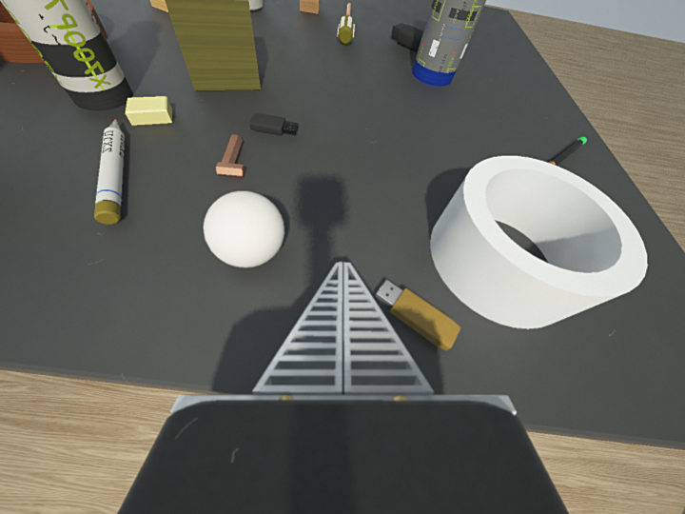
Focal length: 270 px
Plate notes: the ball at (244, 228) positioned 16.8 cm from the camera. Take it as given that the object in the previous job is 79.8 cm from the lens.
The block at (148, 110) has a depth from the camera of 27.3 cm.
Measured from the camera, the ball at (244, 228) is 16.8 cm away.
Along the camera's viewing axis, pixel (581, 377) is 19.3 cm out.
